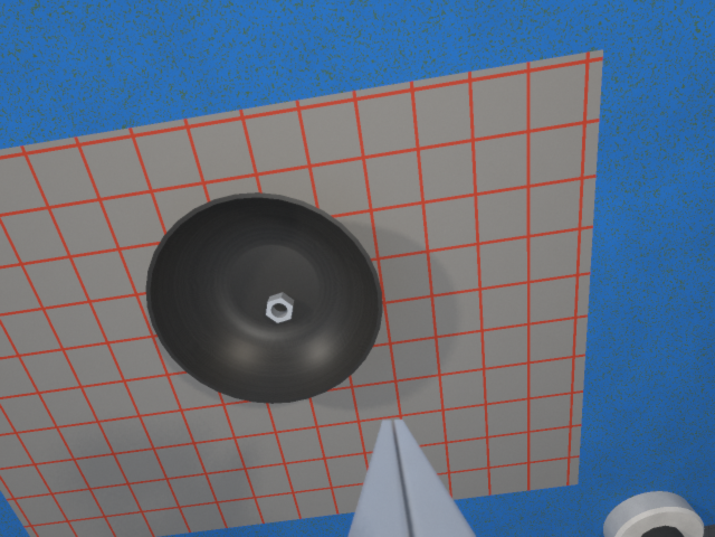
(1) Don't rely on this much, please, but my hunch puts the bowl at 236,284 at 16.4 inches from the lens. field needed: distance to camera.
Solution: 13 inches
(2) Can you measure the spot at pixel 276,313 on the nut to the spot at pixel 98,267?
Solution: 5.5 inches
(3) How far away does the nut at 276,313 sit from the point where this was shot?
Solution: 13.2 inches
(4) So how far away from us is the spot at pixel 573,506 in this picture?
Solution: 17.1 inches
